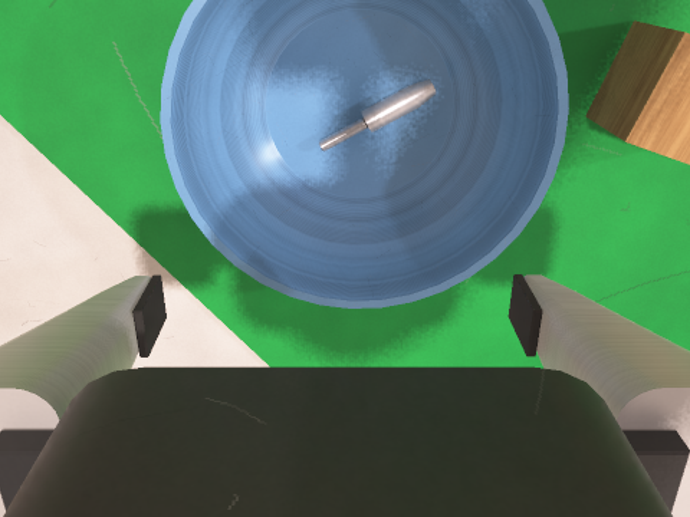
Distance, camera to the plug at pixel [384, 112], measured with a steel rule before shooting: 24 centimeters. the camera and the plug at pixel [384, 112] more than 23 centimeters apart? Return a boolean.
True
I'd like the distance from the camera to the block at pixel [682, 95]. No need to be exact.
22 centimeters.
